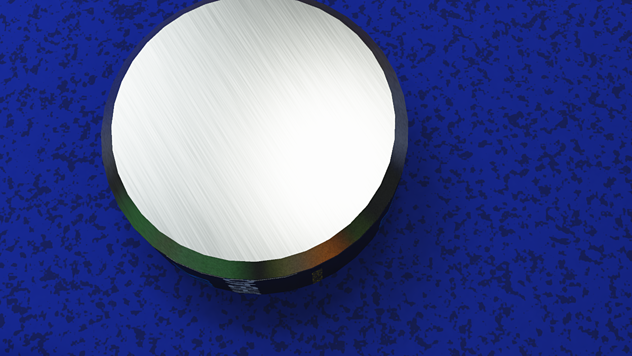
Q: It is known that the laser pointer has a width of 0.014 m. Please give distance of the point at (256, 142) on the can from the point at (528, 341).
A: 0.099 m.
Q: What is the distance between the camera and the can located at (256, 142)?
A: 0.205 m.
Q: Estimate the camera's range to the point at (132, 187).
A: 0.202 m.
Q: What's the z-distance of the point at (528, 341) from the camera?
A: 0.223 m.
